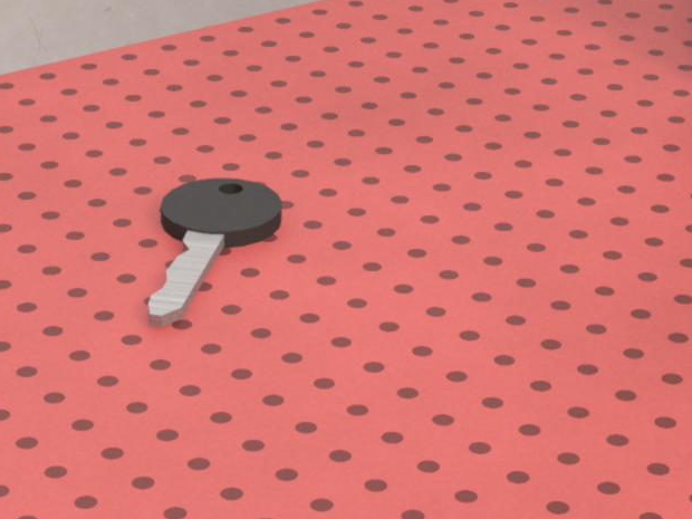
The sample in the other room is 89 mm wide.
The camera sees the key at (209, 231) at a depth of 361 mm.
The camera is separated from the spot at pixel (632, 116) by 408 mm.
